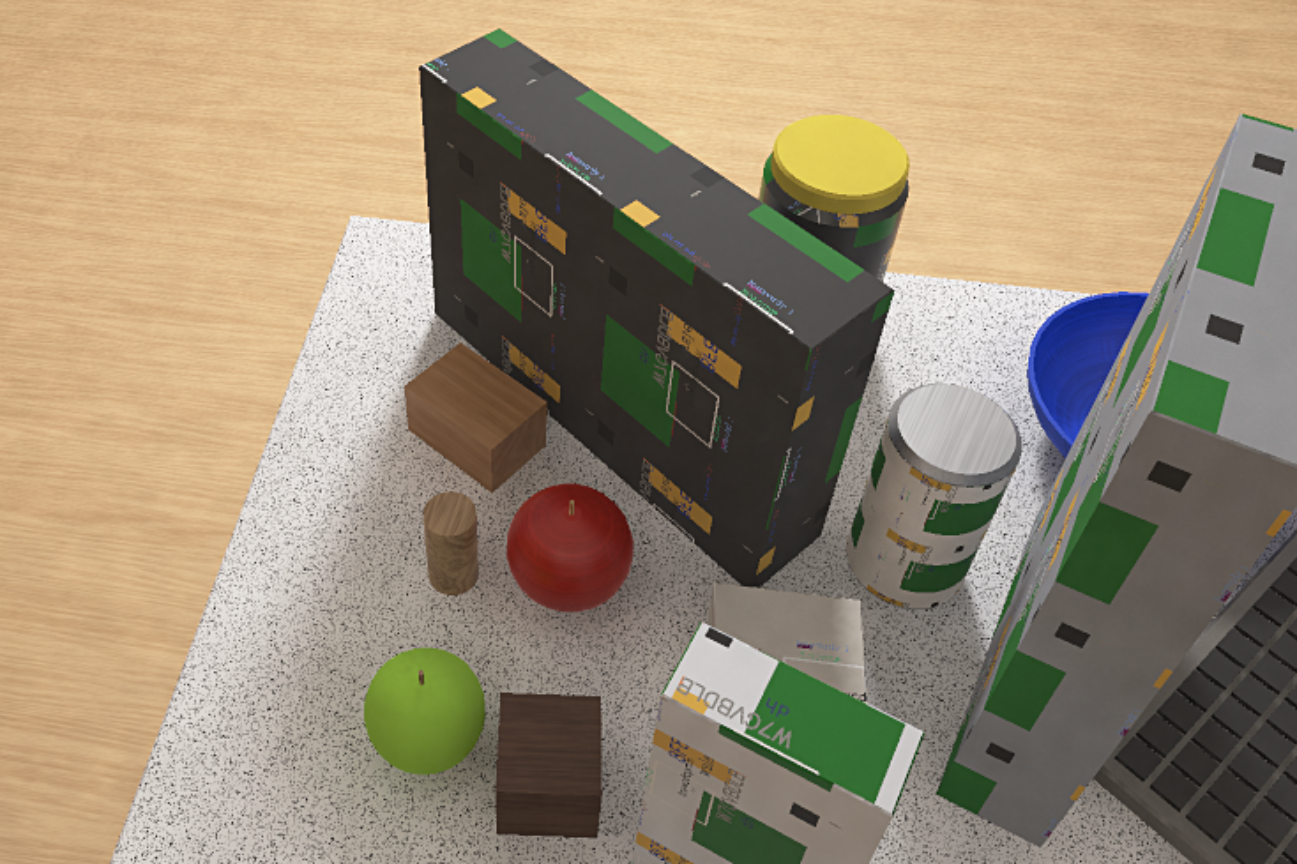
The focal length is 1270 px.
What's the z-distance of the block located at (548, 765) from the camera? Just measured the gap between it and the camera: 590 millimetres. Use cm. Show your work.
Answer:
Depth = 59.0 cm (as stated)
No estimate is needed, so the answer is 59.0 cm.
